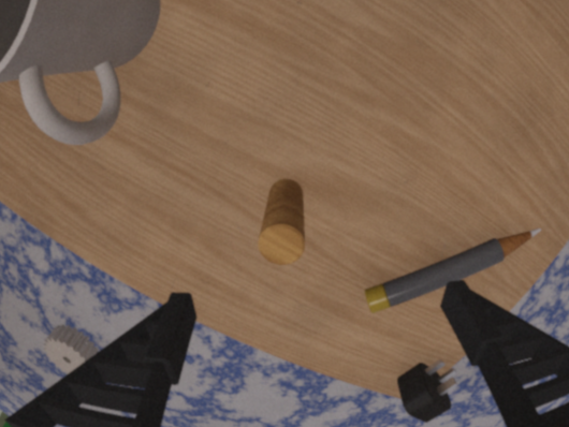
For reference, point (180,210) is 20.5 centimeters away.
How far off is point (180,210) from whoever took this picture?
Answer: Using the given value, 20.5 centimeters.
